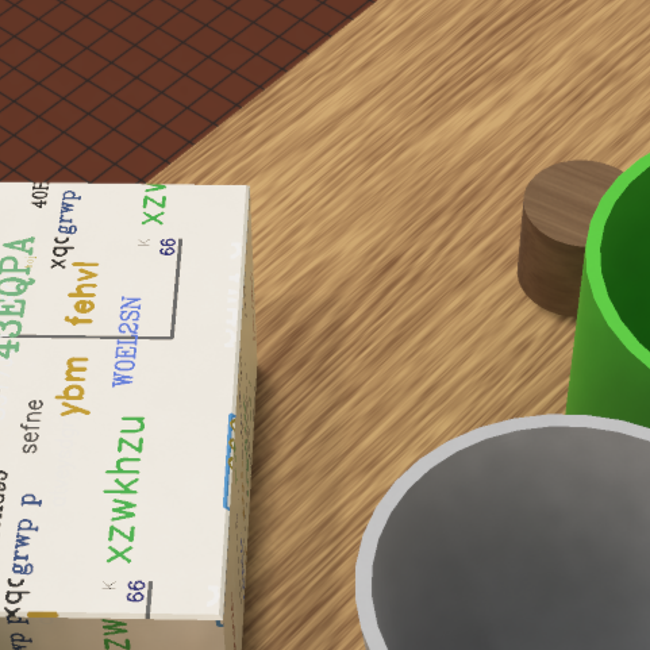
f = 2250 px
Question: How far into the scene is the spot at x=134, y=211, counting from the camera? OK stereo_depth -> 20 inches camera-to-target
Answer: The camera is 20 inches from the spot at x=134, y=211.

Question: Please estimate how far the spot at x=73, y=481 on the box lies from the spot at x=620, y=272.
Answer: Straight line: 5.2 inches.

